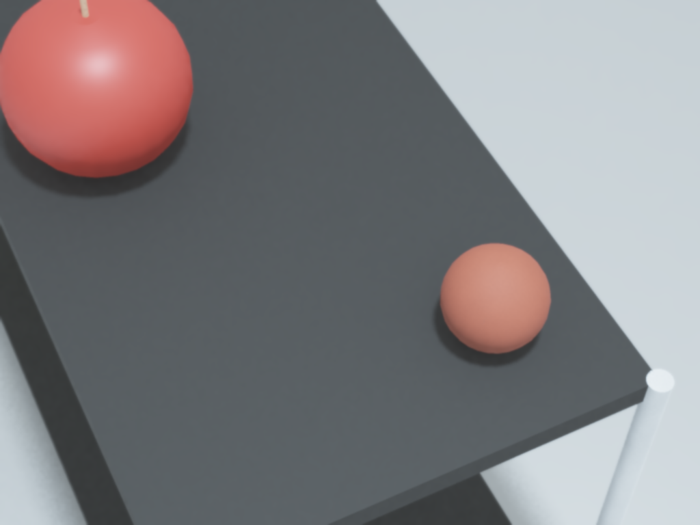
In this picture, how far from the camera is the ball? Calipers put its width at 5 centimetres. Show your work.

Physical size ~ 5.0 cm, as given
Endpoints: (456, 259), (533, 336)
Size in the image = sqrt((533 - 456)**2 + (336 - 259)**2) = 109 px
Focal length ~ 1400 px
Depth = focal length * physical size / size in the image = 1400 * 5.0 / 109 = 64.2 cm
